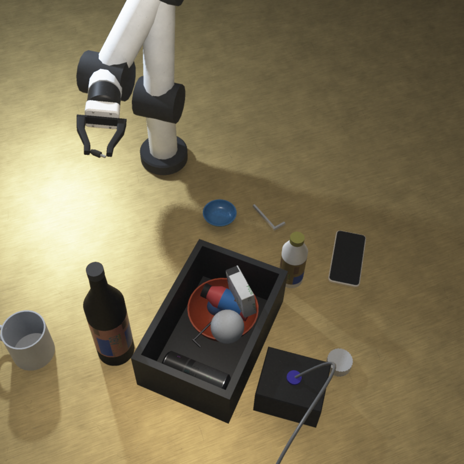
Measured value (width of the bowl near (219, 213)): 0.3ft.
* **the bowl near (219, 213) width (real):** 0.3ft
